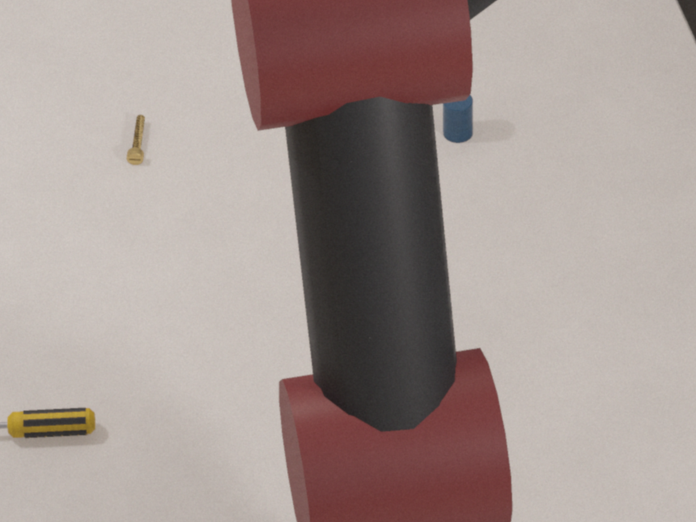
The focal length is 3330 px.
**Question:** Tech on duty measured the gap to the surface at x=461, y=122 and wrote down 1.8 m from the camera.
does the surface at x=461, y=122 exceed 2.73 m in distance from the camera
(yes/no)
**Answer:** No.

